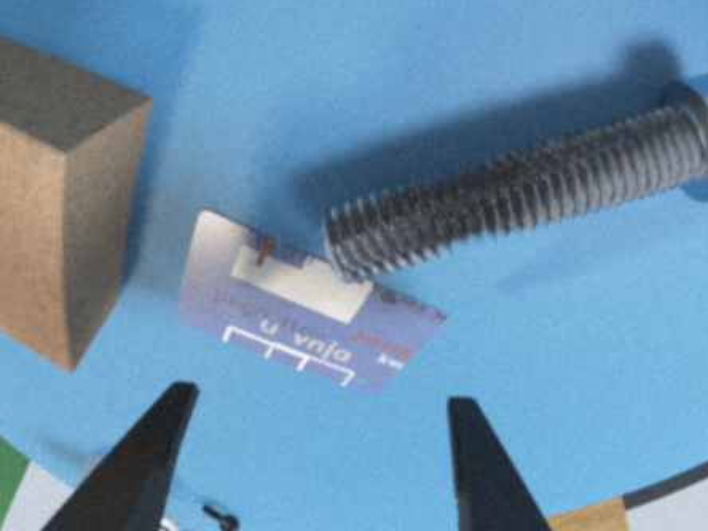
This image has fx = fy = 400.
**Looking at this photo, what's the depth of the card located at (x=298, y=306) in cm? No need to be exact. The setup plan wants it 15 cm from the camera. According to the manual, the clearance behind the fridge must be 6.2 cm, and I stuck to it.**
Approx. 13 cm.

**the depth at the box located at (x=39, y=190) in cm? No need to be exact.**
Approx. 7 cm.

